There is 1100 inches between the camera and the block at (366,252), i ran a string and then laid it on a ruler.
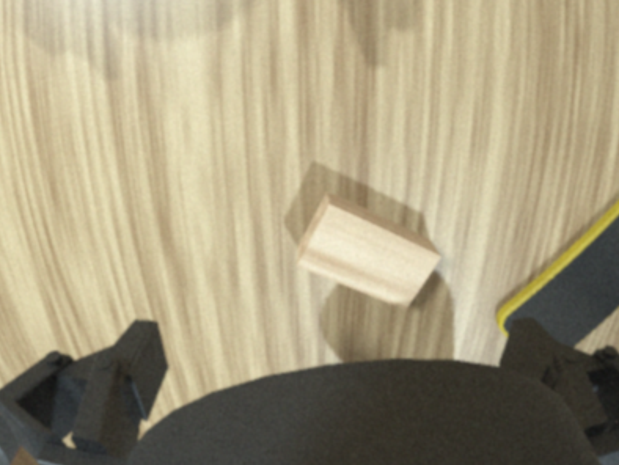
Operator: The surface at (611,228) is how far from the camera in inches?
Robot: Approximately 7.4 inches.
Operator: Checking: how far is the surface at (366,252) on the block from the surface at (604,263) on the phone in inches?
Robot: Approximately 6.1 inches.
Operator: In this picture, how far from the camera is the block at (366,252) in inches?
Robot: About 7.1 inches, going by the photo. Is 1100 inches a typo?
